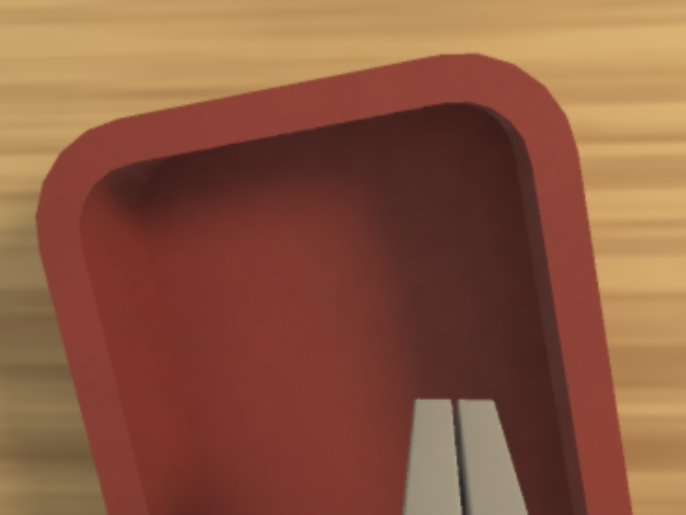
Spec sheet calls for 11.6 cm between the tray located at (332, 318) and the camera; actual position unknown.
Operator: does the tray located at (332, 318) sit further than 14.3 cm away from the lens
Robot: Yes
